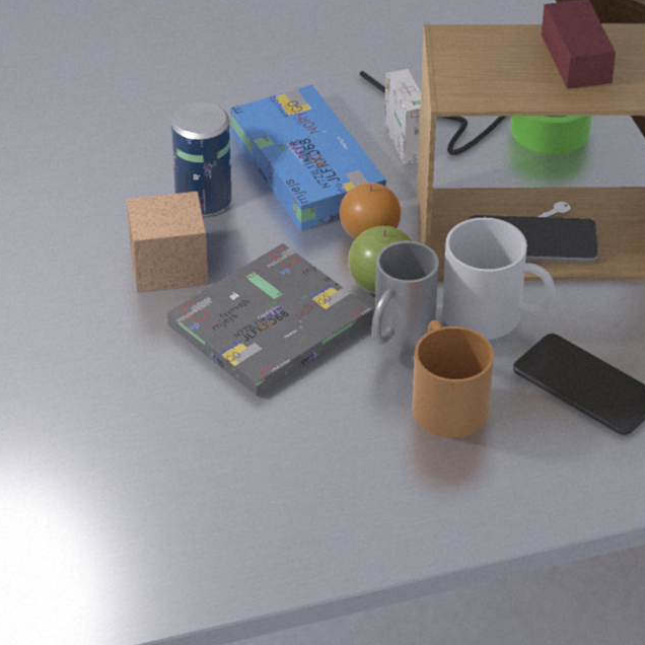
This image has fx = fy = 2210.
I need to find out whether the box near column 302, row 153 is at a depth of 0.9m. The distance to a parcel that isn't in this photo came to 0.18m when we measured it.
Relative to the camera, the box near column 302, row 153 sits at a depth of 2.6m.
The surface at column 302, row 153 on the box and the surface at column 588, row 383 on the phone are 0.5m apart.
